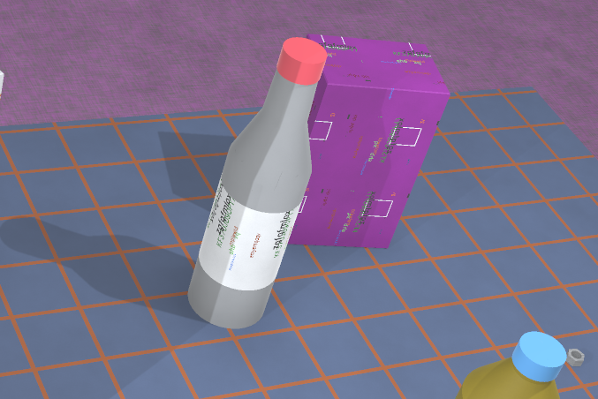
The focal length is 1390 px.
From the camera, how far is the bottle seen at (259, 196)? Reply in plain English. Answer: Looks like 957 mm.
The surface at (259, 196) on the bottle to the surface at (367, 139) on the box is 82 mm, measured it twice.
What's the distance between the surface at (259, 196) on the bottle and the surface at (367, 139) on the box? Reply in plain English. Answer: No need to estimate: it's 82 mm.
